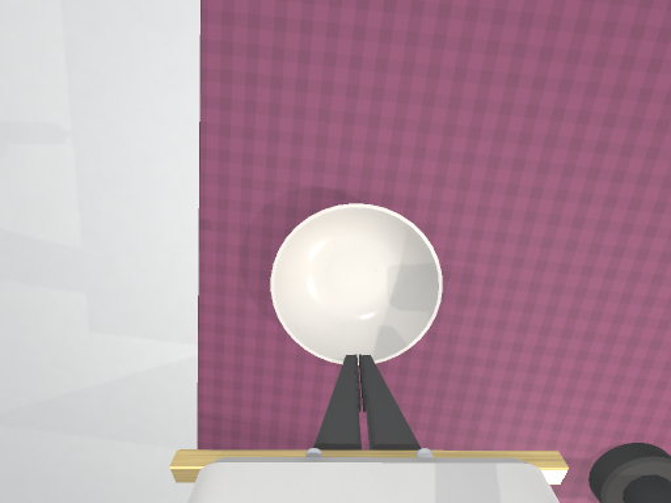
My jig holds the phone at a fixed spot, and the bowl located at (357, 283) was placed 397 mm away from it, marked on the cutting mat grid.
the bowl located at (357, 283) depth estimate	397 mm
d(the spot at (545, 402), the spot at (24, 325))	2455 mm
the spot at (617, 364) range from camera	414 mm
